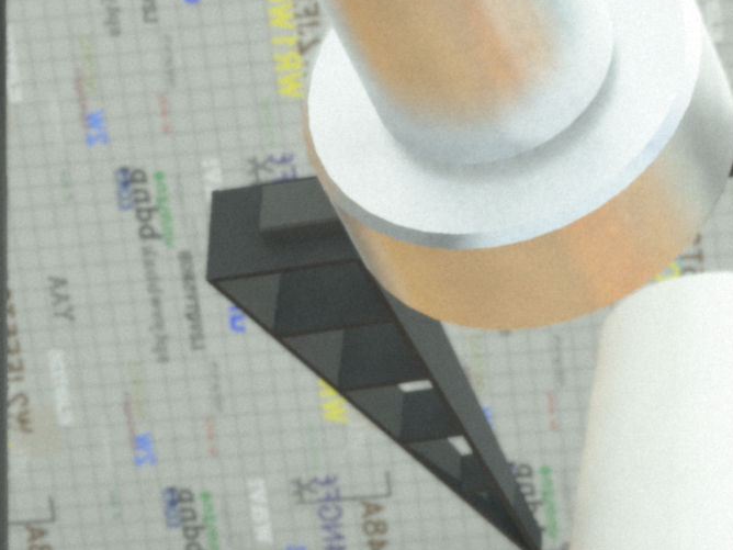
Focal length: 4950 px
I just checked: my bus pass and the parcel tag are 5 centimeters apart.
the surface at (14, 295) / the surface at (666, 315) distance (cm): 275
